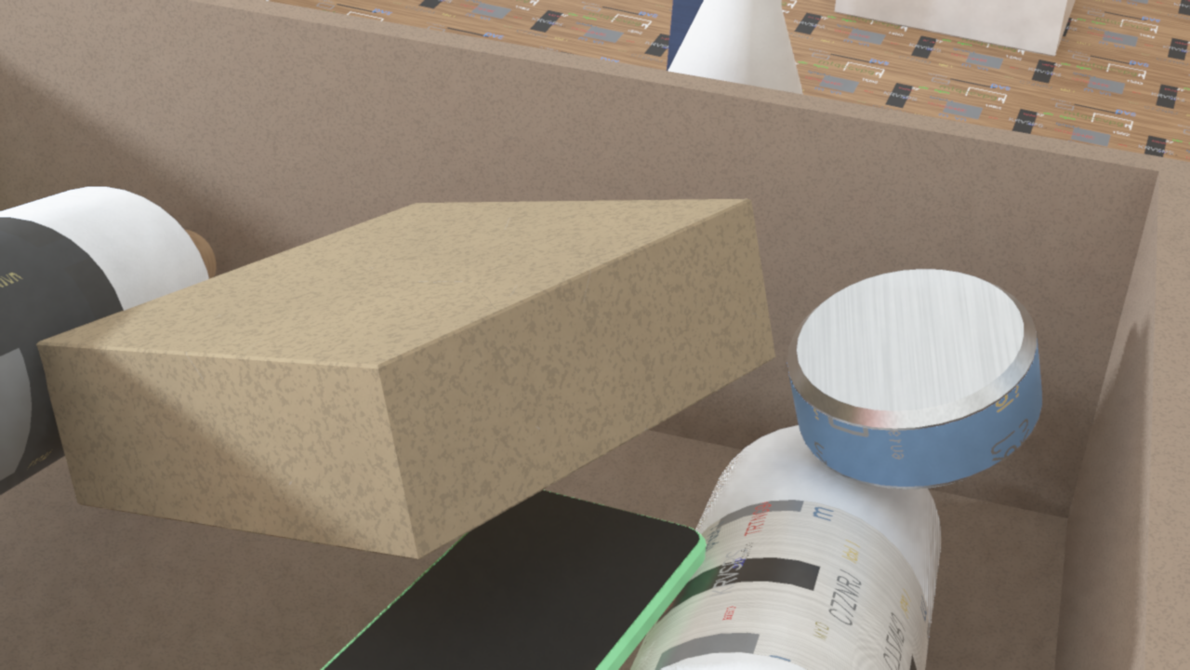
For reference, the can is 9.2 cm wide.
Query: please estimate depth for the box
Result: The depth is 55.4 cm.
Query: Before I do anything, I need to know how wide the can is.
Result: You said it's 9.2 cm.
